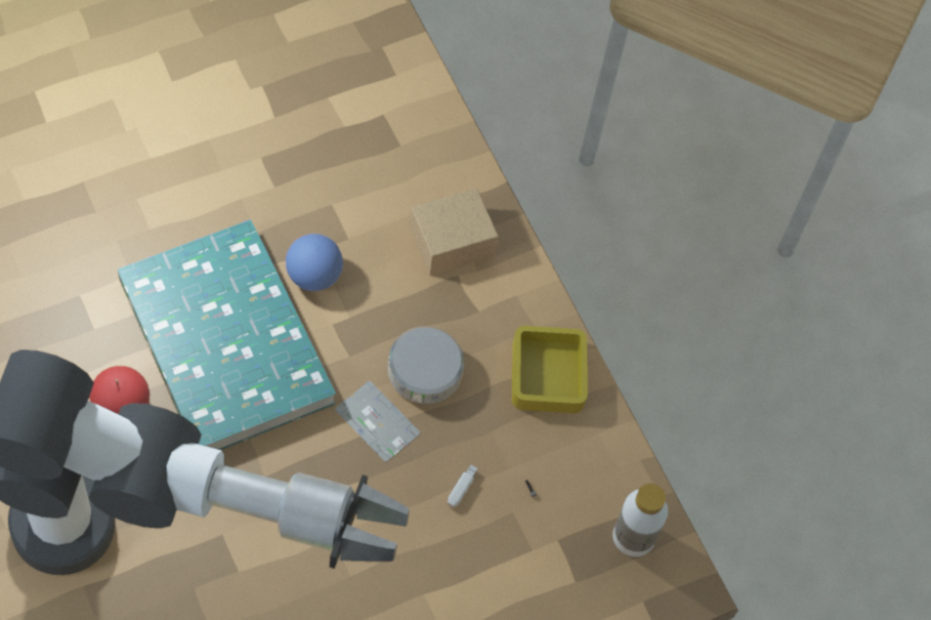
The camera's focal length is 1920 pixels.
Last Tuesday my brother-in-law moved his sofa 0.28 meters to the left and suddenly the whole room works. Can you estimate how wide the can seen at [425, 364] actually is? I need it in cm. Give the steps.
Depth: about 215.5 cm
Endpoints: (388, 365), (463, 365)
Span in pixels = 463 - 388 = 75 px
Actual span = depth * span in pixels / focal length = 215.5 * 75 / 1920 = 8.4 cm
